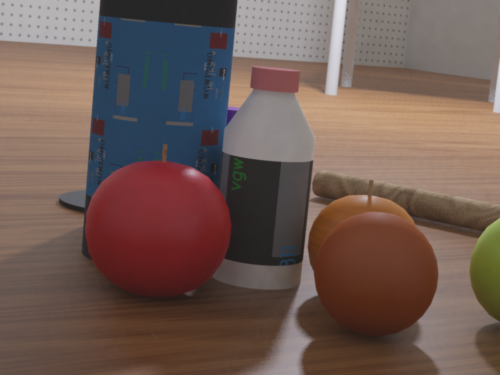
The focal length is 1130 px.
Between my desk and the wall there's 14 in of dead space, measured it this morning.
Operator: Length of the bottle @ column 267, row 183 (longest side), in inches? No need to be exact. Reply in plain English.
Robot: 5 in or so.
